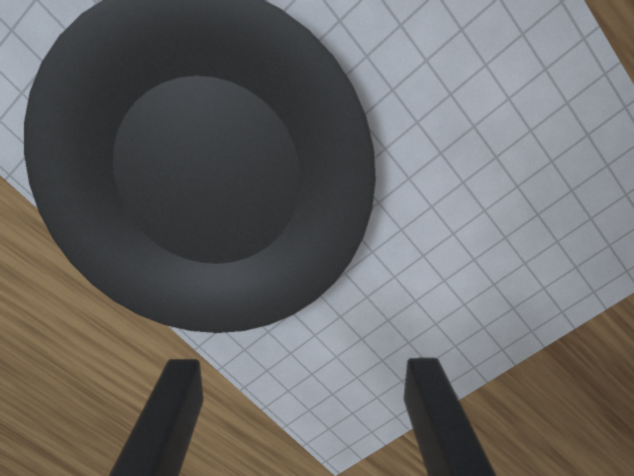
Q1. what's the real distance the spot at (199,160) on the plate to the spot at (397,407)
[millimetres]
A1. Around 203 millimetres

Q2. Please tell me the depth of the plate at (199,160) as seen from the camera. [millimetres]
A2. Around 220 millimetres

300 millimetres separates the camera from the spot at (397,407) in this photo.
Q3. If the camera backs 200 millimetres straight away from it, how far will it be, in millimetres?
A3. 500 millimetres

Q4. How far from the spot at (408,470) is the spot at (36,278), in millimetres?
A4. Around 305 millimetres

